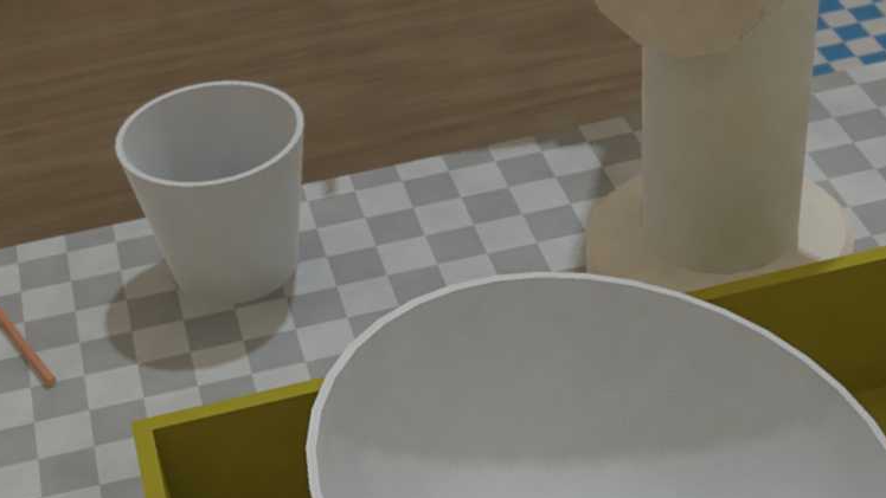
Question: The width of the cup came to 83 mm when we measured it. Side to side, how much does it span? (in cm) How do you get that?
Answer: Physical size ≈ 8.3 cm (given)
Answer: 8.3 cm
